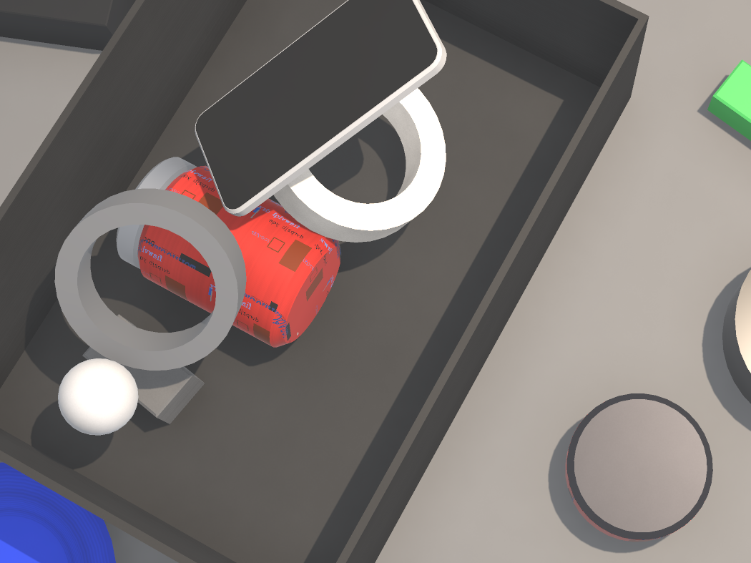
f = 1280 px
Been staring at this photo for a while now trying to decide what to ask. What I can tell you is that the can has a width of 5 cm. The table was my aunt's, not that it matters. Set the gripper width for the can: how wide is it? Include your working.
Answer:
Physical size ~ 5.0 cm (your figure)
There's nothing to calculate: the width is 5.0 cm.
